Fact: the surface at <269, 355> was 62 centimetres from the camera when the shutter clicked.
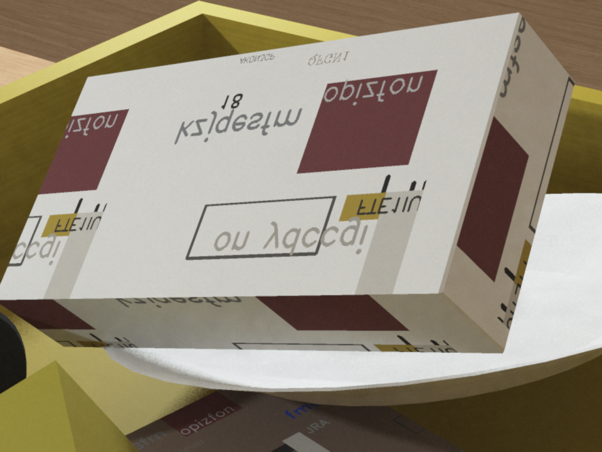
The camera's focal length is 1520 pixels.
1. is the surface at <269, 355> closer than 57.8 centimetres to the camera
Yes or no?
no
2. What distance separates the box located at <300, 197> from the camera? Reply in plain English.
Along the camera's viewing axis, the box located at <300, 197> is 51.1 centimetres out.
